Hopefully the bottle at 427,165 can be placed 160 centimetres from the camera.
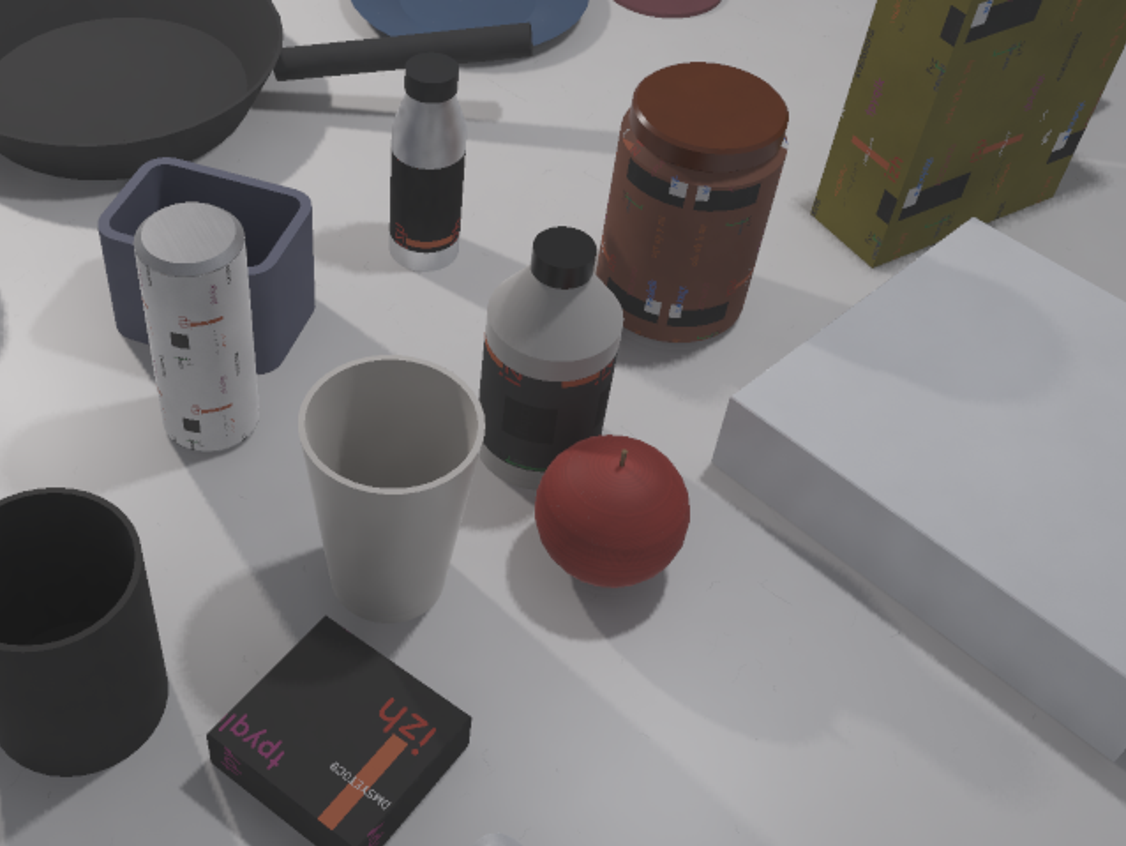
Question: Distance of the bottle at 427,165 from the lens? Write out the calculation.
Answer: Physical span ≈ 4.1 cm
Opposite edges: (390, 160), (462, 164)
Span in the image = √((462 - 390)² + (164 - 160)²) = 72 px
Focal length ≈ 1360 px
Depth = focal length · physical span / span in the image = 1360 · 4.1 / 72 = 77.4 cm
